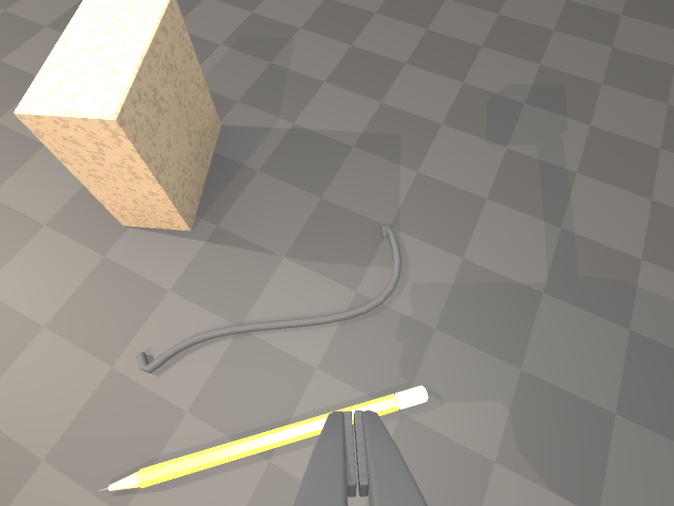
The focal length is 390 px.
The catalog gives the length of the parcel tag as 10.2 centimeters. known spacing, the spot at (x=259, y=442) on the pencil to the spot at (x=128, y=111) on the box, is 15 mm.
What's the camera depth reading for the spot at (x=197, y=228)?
22.4 centimeters.
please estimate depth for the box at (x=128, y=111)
15.4 centimeters.
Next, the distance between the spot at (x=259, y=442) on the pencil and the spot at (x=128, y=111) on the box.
About 14.9 centimeters, going by the photo. Is 15 mm a typo?
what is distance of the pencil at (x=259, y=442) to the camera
16.8 centimeters.
